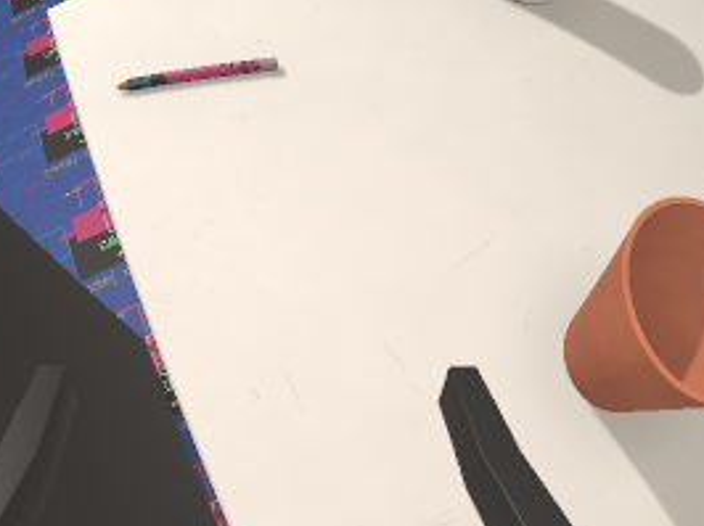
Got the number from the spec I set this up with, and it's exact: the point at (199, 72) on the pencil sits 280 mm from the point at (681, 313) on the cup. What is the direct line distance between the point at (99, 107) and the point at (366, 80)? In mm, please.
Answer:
About 157 mm.
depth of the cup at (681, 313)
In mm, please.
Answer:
About 229 mm.
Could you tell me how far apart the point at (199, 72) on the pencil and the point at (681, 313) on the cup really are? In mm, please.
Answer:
280 mm.
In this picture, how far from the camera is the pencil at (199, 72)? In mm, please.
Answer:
About 300 mm.
